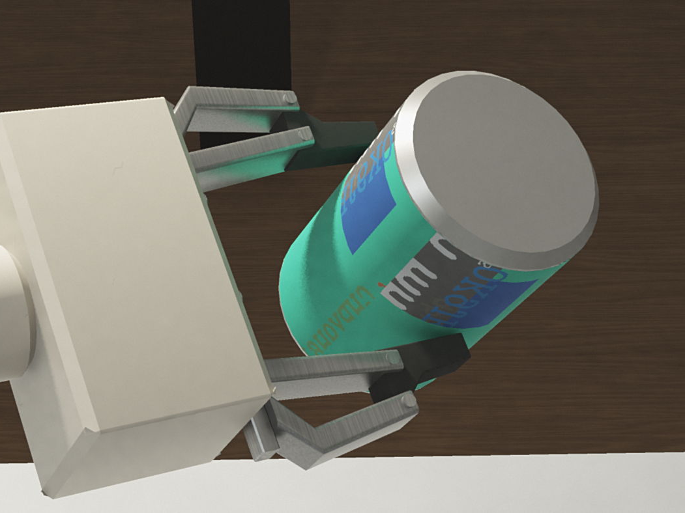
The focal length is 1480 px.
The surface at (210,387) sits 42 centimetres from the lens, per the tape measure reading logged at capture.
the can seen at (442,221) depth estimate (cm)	45
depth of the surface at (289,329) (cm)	53
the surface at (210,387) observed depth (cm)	42
